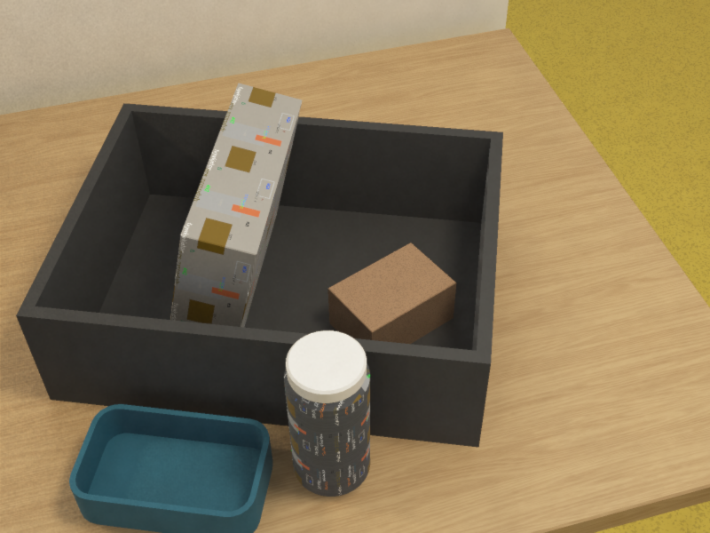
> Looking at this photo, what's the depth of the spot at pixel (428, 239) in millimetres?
roughly 1035 millimeters
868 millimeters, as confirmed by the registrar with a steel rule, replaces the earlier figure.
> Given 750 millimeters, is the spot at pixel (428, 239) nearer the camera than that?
no
